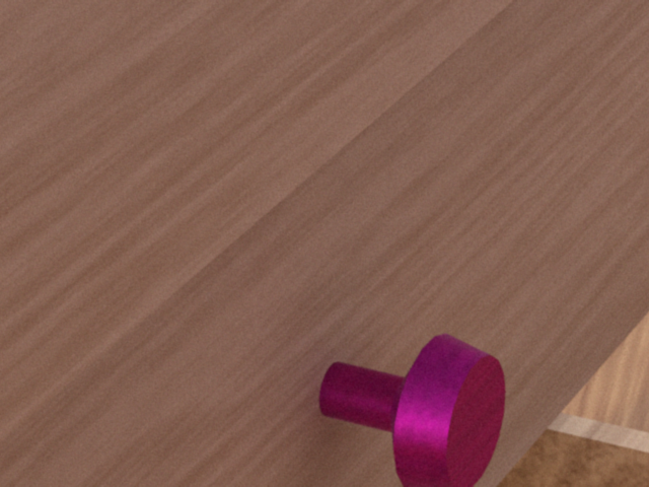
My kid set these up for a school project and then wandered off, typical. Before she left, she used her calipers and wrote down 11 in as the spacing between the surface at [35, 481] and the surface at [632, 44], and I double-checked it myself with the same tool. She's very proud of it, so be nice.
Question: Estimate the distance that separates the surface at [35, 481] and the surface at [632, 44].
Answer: 11 in

